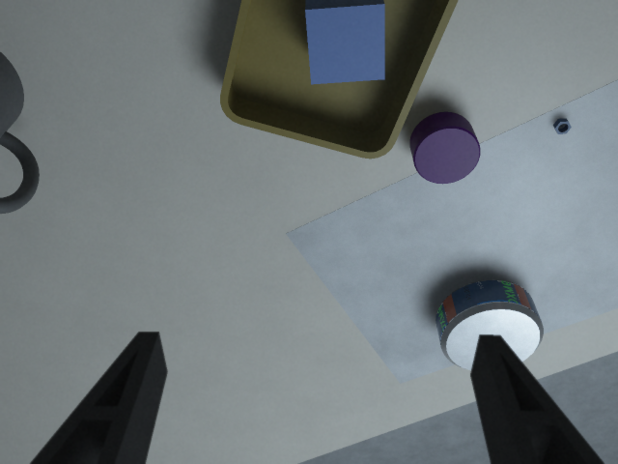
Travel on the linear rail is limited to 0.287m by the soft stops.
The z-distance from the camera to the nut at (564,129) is 0.418m.
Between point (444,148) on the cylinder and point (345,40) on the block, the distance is 0.11m.
